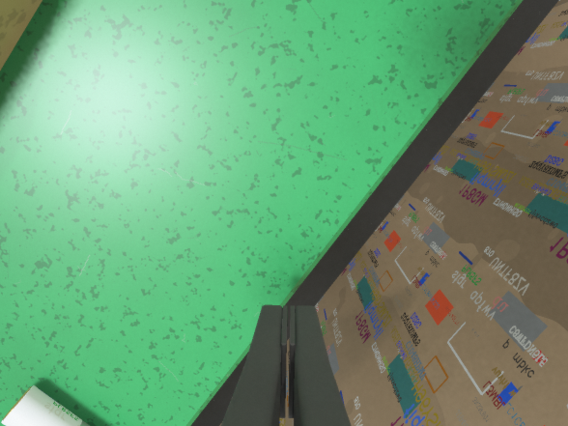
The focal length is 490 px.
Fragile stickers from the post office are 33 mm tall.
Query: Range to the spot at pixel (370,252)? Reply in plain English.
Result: I'd say 950 mm.
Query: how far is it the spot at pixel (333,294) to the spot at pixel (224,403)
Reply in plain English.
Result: Roughly 372 mm.
